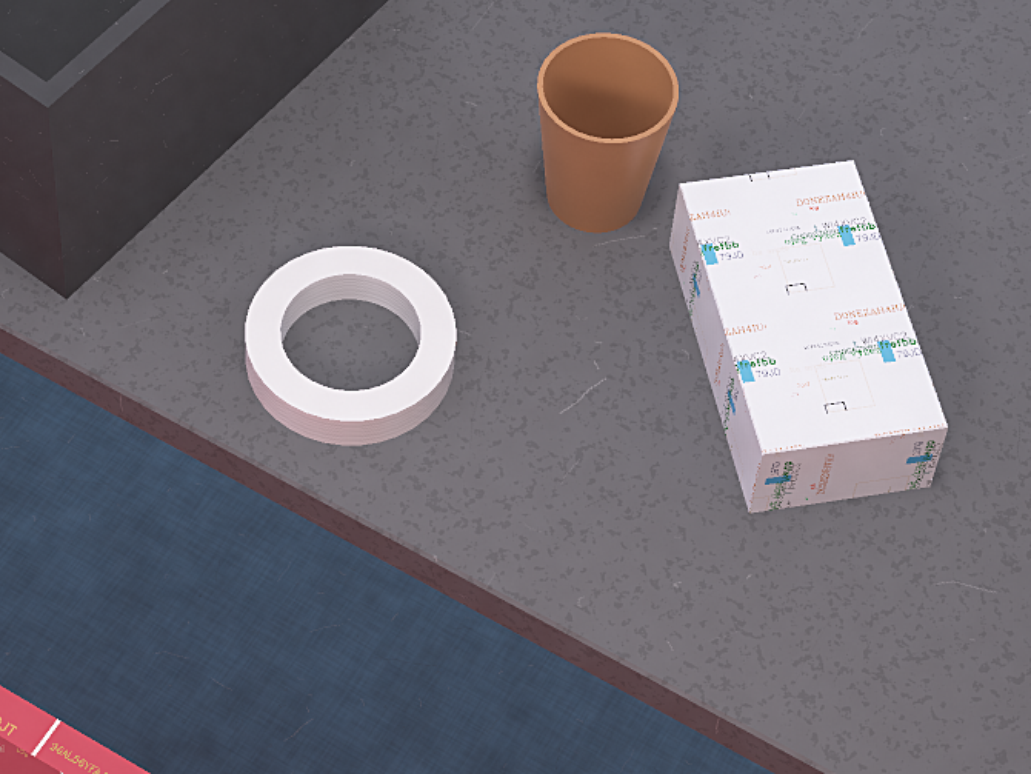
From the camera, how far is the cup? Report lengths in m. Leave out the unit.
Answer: 1.72
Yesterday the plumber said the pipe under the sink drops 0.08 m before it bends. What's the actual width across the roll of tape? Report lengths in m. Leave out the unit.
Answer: 0.11
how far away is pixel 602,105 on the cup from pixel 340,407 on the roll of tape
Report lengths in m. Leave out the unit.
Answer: 0.24
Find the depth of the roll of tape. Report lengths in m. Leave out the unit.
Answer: 1.61
